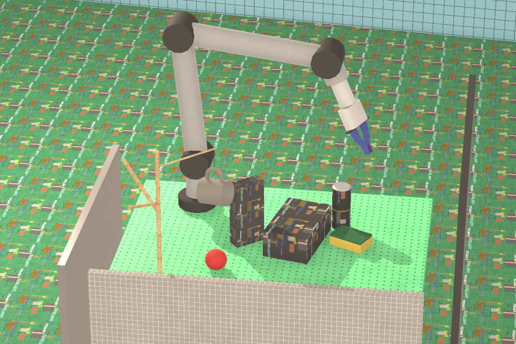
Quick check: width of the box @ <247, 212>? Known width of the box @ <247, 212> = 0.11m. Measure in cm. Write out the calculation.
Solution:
Real size = 11.0 cm (as stated)
No estimate is needed, so the answer is 11.0 cm.
